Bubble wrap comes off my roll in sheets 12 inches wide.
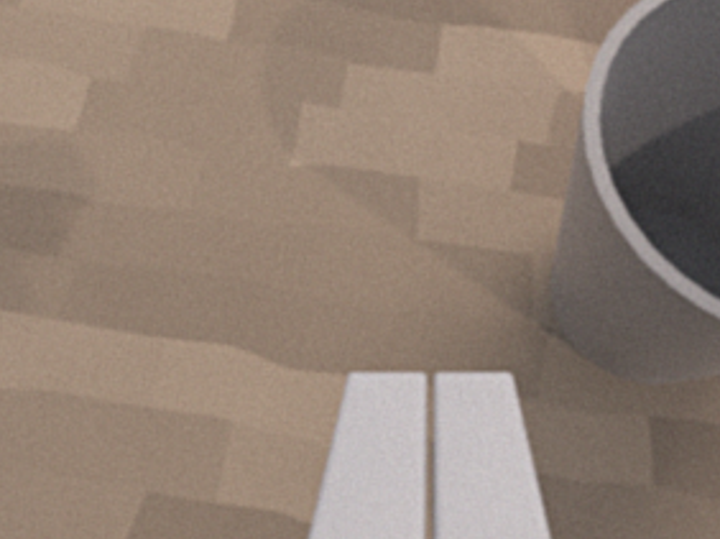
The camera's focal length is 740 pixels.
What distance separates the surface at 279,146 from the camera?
Close to 9.4 inches.
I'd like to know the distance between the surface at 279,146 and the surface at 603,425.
About 5.2 inches.
